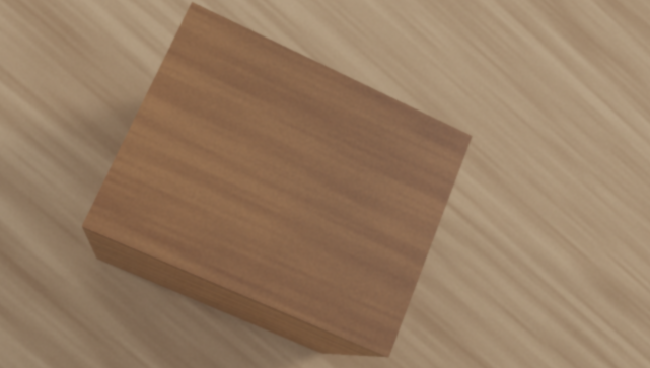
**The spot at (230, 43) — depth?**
Roughly 18.2 centimetres.

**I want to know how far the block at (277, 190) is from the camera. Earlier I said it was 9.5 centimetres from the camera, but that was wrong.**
Roughly 17.9 centimetres.

